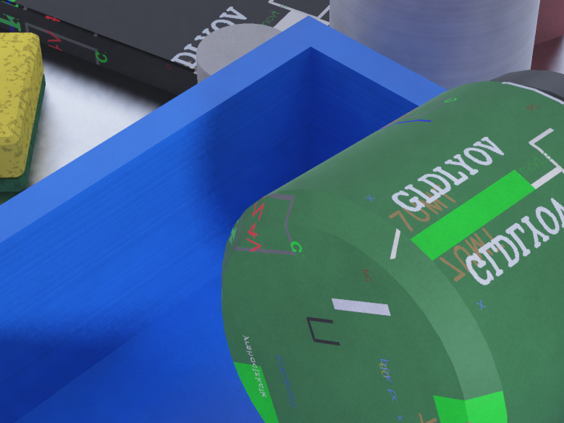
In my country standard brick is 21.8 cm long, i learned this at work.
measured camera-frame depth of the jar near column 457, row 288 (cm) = 31
